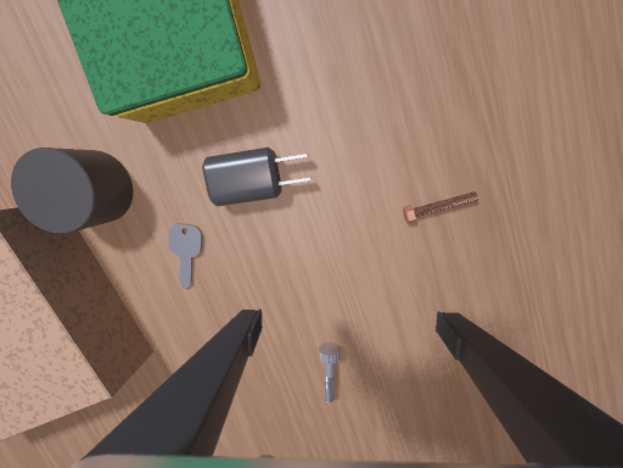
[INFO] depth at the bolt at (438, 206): 7 inches
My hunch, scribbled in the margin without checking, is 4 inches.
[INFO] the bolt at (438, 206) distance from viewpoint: 7 inches
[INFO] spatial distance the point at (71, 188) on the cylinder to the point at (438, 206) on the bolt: 8 inches
